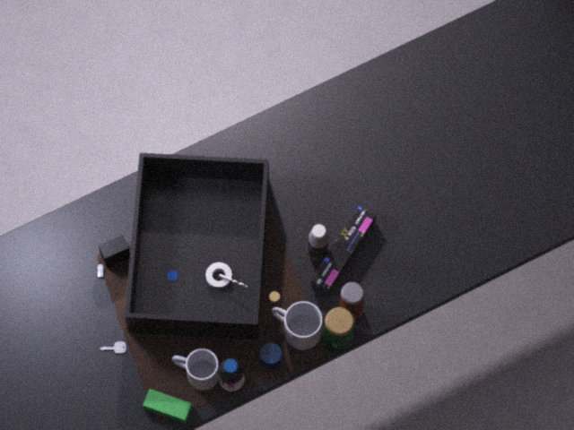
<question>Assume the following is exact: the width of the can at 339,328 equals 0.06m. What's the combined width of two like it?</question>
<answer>0.12m.</answer>
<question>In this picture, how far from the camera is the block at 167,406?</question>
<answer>4.3m.</answer>
